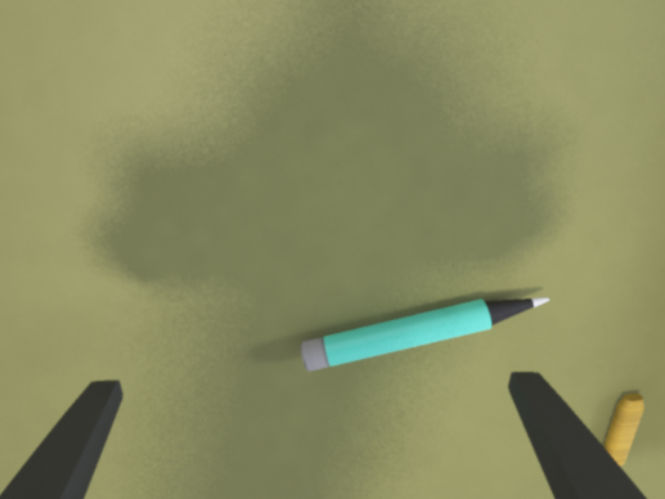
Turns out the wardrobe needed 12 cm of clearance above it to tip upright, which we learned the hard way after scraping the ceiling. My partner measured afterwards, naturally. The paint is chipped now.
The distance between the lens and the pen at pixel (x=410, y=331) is 18 cm.
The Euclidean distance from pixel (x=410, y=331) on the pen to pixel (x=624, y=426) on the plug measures 12 cm.
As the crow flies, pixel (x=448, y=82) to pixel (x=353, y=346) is 9 cm.
